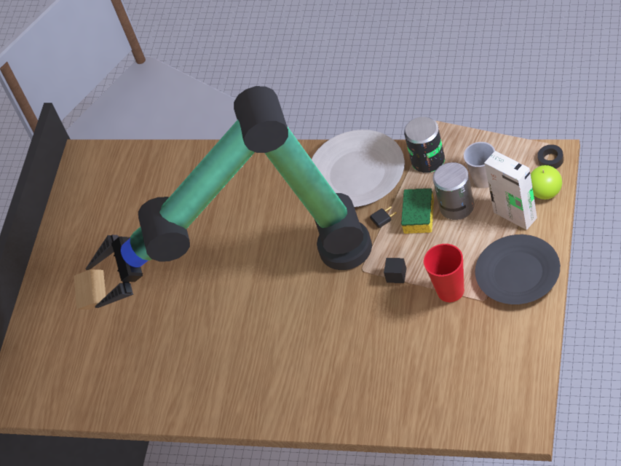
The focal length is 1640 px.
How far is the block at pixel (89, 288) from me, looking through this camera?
Approximately 3.33 meters.
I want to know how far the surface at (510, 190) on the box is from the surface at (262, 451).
Approximately 1.29 meters.
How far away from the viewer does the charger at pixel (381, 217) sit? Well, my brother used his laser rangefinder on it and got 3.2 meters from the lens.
3.2 meters.
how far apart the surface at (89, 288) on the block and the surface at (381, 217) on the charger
Approximately 0.59 meters.
